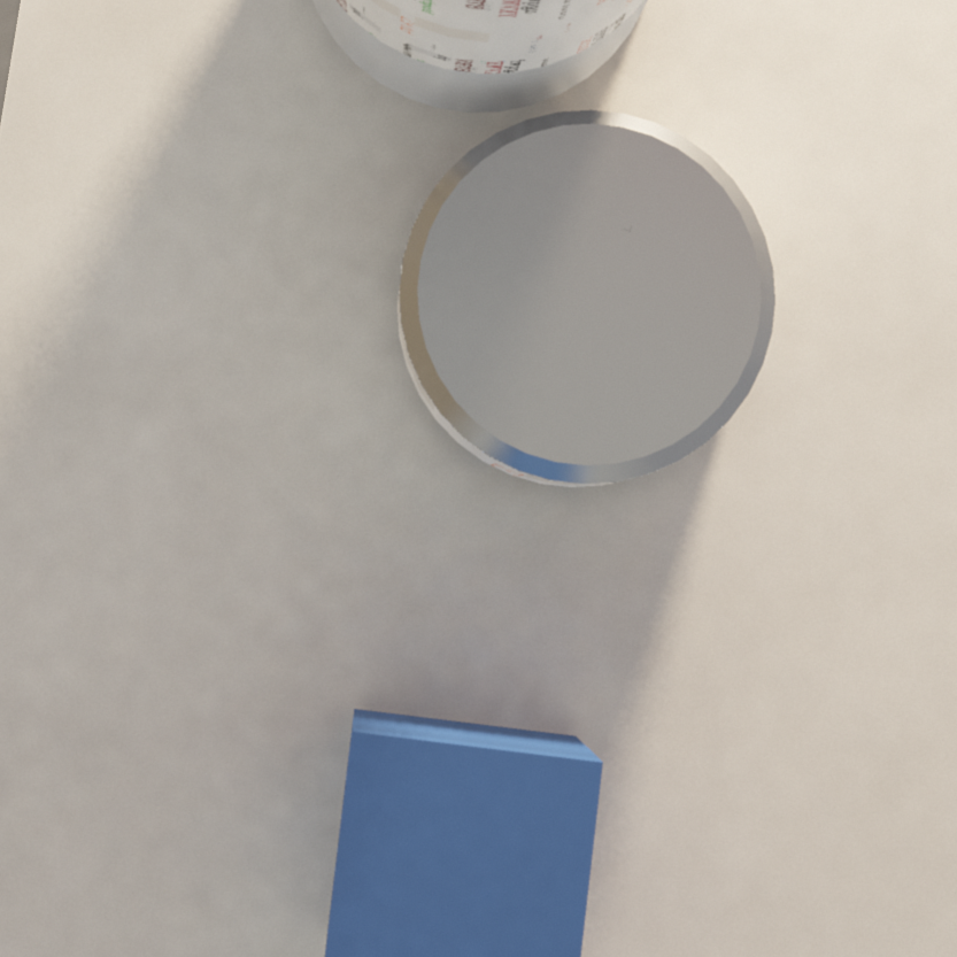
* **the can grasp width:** 8.5 centimetres
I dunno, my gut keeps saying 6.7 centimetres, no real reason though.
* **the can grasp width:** 8.5 centimetres
